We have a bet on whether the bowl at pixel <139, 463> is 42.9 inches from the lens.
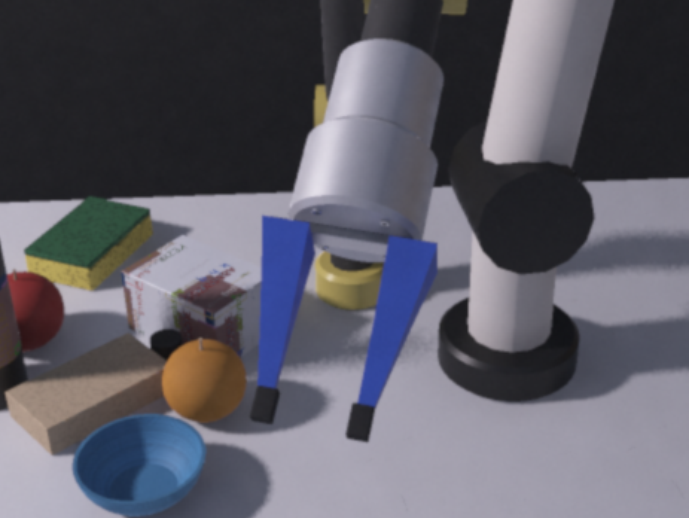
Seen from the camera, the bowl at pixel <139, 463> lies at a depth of 33.6 inches.
